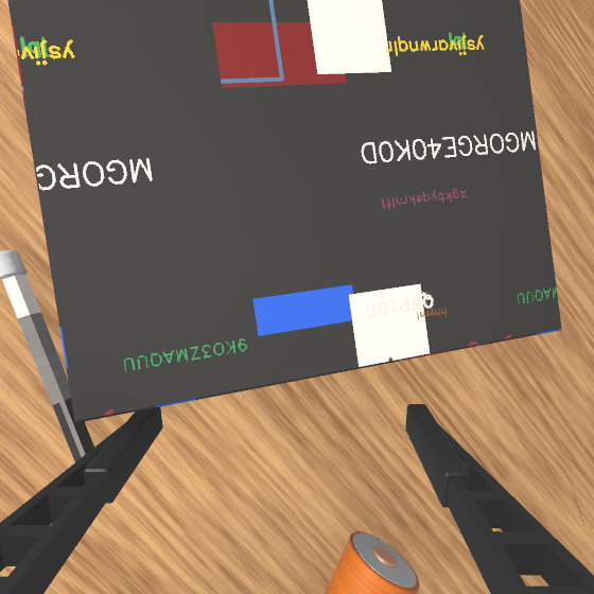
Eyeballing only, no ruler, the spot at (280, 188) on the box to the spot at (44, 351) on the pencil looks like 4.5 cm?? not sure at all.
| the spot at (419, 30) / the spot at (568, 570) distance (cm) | 14.6 |
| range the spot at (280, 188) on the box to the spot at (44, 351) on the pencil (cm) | 9 |
